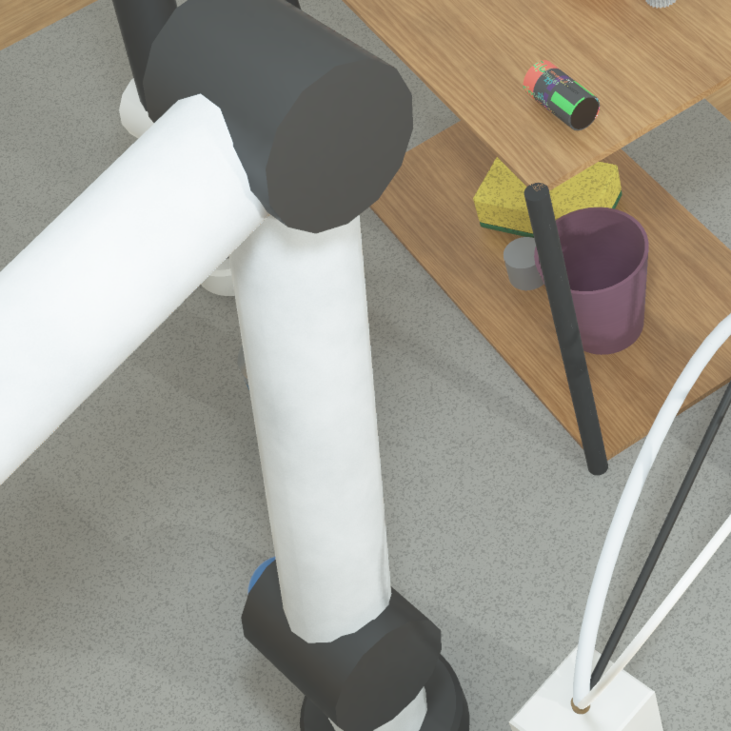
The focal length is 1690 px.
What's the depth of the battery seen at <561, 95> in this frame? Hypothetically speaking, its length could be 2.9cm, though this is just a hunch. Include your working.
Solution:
True span ≈ 5.6 cm
Endpoints: (528, 69), (593, 120)
Span in the image = √((593 − 528)² + (120 − 69)²) = 83 px
Depth = focal length × true span / span in the image = 1690 × 5.6 / 83 = 114.0 cm
